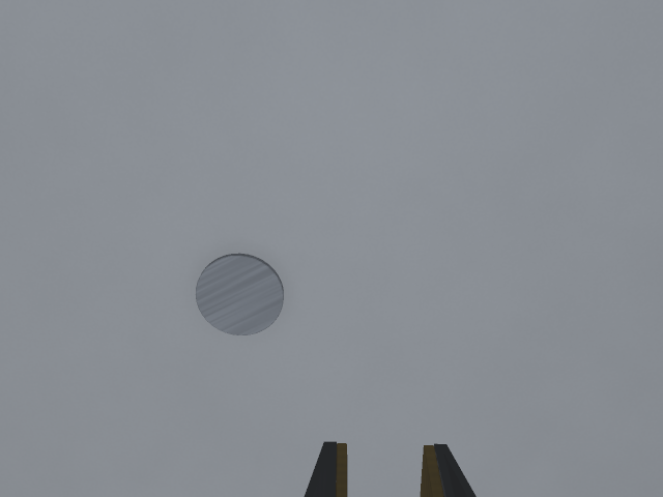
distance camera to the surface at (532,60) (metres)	0.158
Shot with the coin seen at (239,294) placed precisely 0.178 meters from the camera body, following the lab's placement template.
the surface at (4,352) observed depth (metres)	0.187
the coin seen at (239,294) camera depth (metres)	0.178
